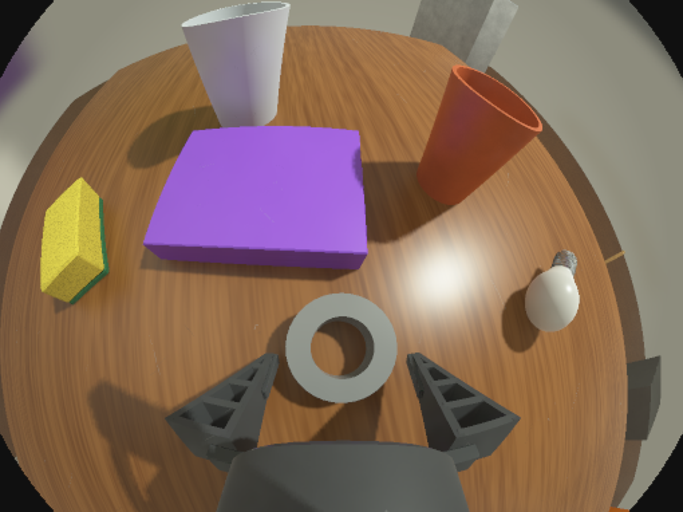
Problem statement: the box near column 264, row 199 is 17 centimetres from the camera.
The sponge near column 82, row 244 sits 12 centimetres from the camera.
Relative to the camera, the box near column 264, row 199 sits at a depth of 17 centimetres.
